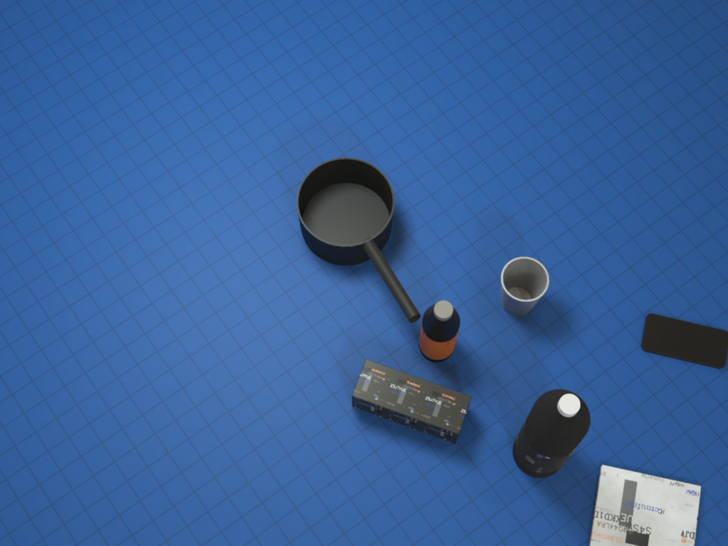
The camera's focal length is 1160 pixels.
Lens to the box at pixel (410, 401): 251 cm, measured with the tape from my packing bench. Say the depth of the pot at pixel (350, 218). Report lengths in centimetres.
around 276 cm
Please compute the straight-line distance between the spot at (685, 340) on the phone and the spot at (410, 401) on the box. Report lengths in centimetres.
around 66 cm
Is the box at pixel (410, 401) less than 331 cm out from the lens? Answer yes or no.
yes
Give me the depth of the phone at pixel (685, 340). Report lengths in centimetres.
around 265 cm
